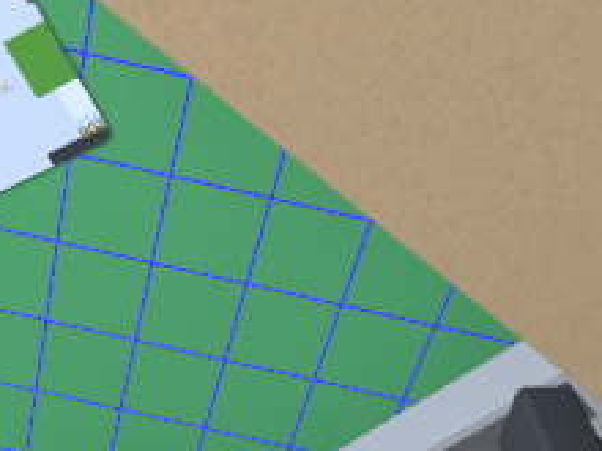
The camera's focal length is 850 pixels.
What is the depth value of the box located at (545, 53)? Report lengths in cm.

18.8 cm

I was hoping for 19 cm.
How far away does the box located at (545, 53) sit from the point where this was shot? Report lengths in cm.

18.8 cm

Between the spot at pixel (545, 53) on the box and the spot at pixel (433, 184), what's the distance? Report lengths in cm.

3.5 cm

